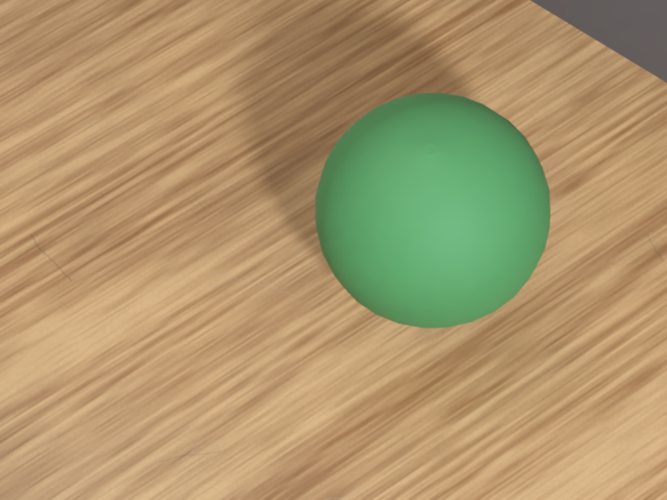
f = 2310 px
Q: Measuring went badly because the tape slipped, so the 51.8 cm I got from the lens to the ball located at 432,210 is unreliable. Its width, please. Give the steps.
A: Depth ≈ 54.8 cm
Edges: (315, 210), (550, 210)
Apparent span = 550 − 315 = 235 px
Actual span = depth × apparent span ÷ focal length = 54.8 × 235 ÷ 2310 = 5.6 cm
